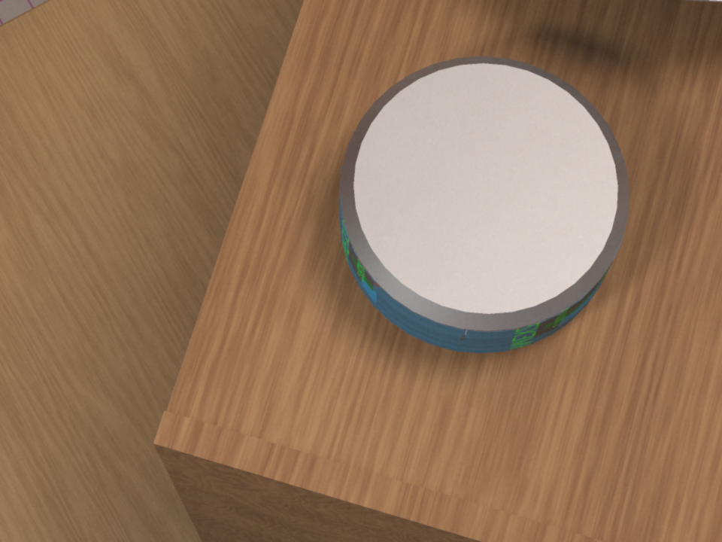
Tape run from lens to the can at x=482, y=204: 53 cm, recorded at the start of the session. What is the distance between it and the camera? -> 53 cm.
